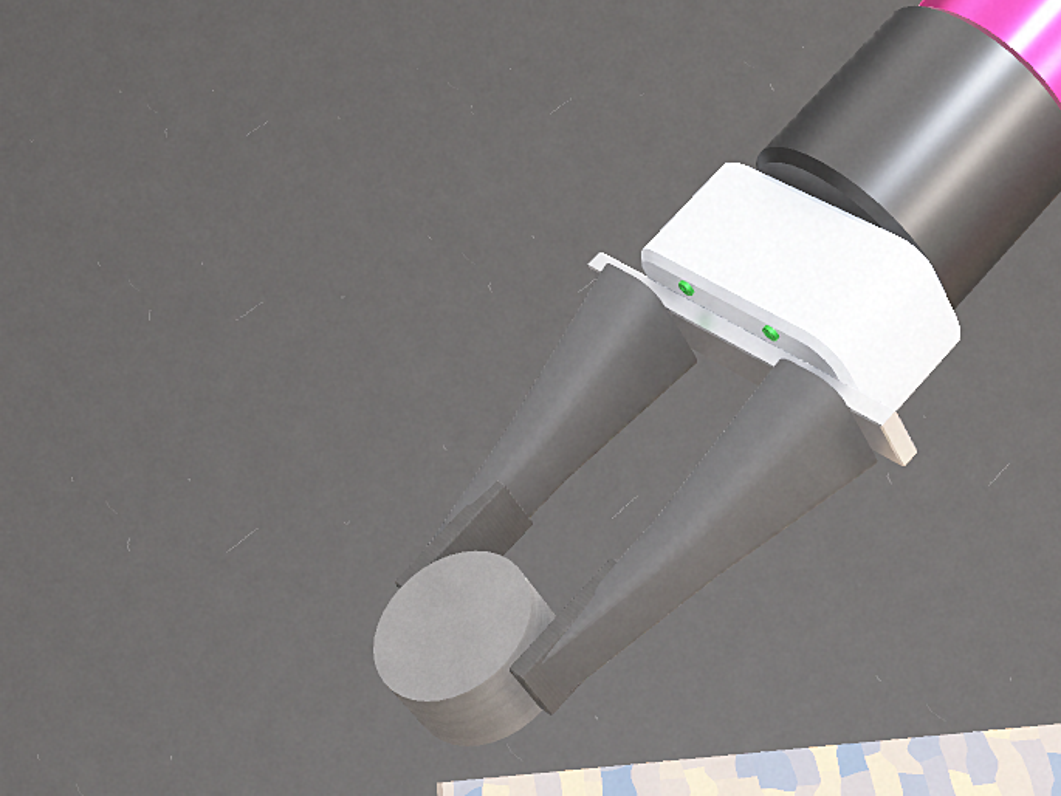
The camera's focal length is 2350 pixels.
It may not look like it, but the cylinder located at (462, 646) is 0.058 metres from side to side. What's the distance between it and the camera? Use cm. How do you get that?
Actual size ≈ 5.8 cm, as given
Edges: (406, 707), (535, 590)
Apparent size = √((535 - 406)² + (707 - 590)²) = 174 px
Depth = focal length × actual size / apparent size = 2350 × 5.8 / 174 = 78.3 cm
